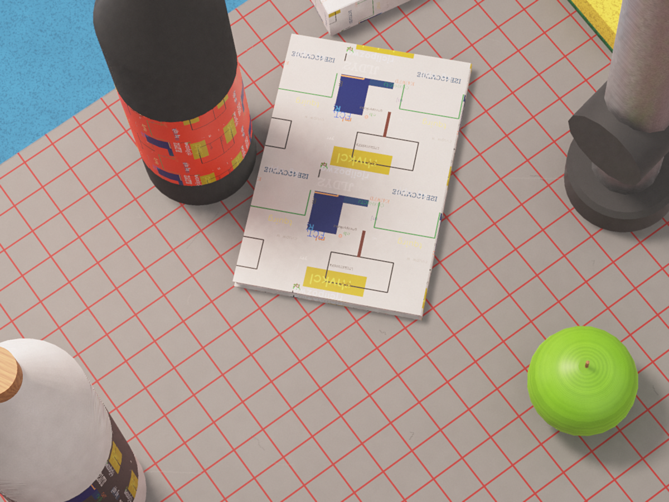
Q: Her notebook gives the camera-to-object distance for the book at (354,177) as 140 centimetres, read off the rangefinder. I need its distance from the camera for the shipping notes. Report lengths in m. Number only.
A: 1.4
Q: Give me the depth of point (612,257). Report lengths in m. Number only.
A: 1.38
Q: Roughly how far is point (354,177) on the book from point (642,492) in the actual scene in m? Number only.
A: 0.32
